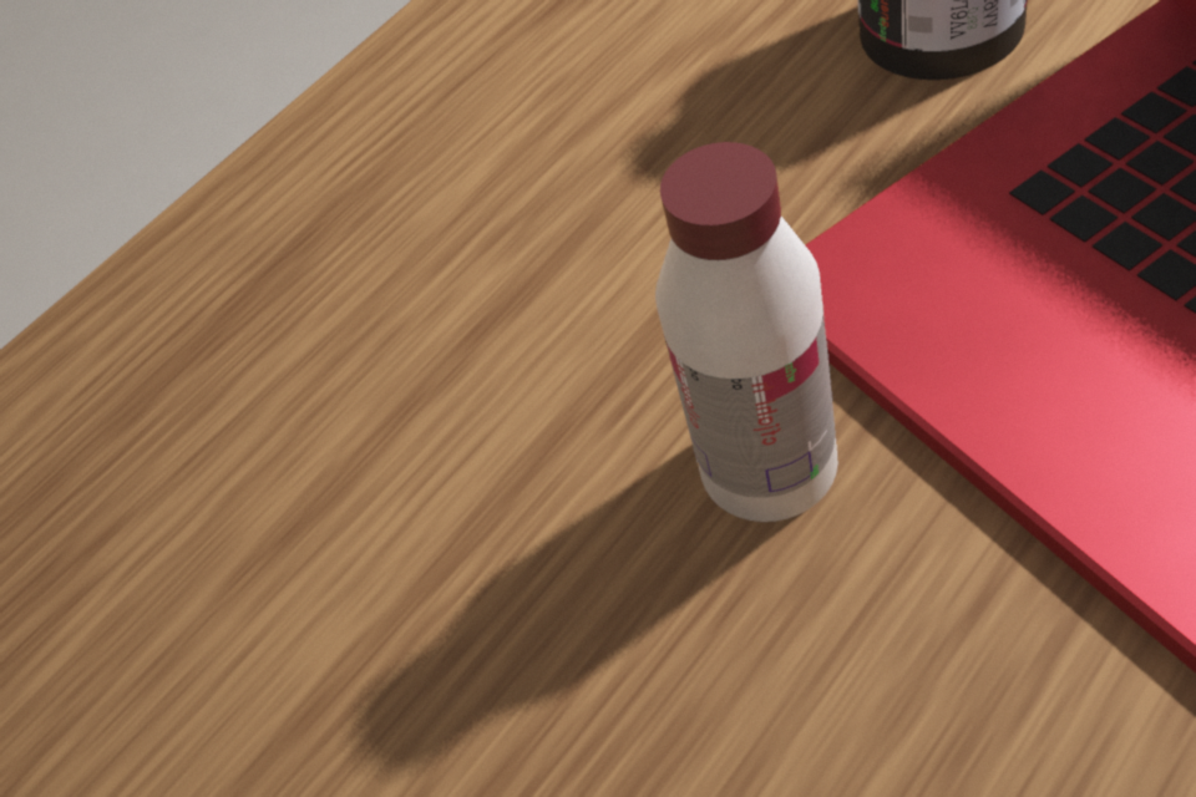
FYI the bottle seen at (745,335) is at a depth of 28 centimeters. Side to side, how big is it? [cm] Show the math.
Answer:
Depth = 28.0 cm, as given
Edge pixels: (665, 341), (823, 323)
Size in the image = sqrt((823 - 665)**2 + (341 - 323)**2) = 159 px
Focal length ~ 1230 px
True size = depth * size in the image / focal length = 28.0 * 159 / 1230 = 3.6 cm
